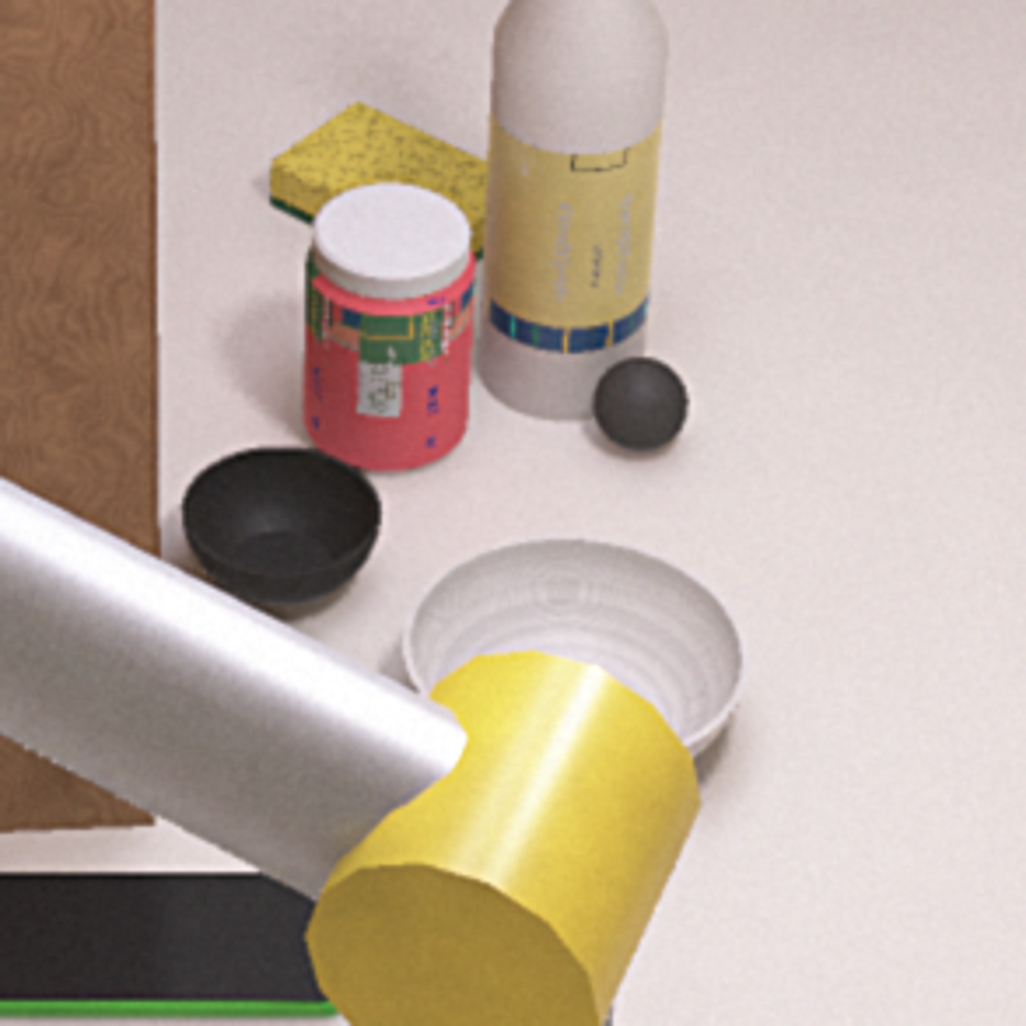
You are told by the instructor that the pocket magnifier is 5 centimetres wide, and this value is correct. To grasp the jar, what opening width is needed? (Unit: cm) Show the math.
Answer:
Distance from the camera ≈ 186.7 cm
Endpoints: (304, 327), (469, 330)
Size in pixels = √((469 − 304)² + (330 − 327)²) = 165 px
Focal length ≈ 4230 px
Real size = distance from the camera × size in pixels ÷ focal length = 186.7 × 165 ÷ 4230 = 7.3 cm
